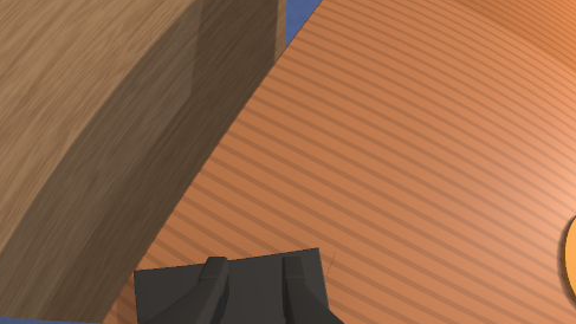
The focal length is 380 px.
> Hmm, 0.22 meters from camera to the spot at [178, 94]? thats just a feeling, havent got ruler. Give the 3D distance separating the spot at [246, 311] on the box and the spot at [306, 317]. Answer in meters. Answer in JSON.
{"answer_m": 0.136}
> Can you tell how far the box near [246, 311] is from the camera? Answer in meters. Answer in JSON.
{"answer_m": 0.214}
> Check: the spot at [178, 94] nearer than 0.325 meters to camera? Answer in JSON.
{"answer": false}
